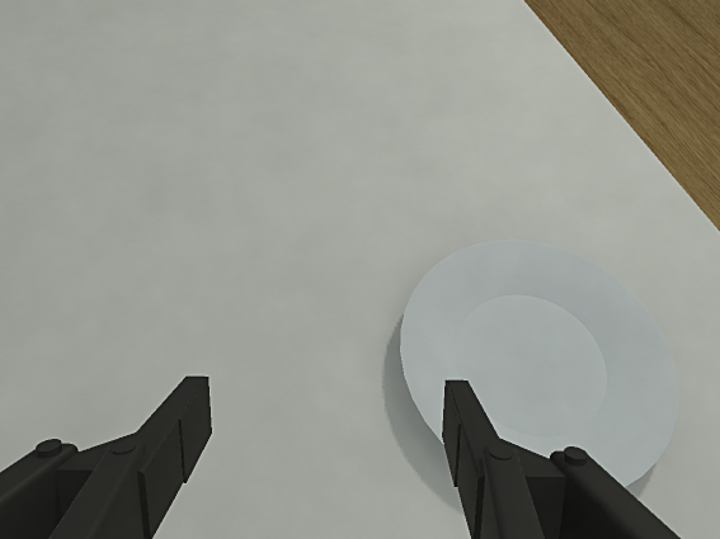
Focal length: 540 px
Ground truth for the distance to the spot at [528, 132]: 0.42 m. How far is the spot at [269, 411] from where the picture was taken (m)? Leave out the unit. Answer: 0.29
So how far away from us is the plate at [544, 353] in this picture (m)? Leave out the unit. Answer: 0.314
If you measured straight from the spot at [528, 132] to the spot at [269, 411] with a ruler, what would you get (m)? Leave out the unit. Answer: 0.288
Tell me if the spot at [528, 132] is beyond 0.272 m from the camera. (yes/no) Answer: Yes
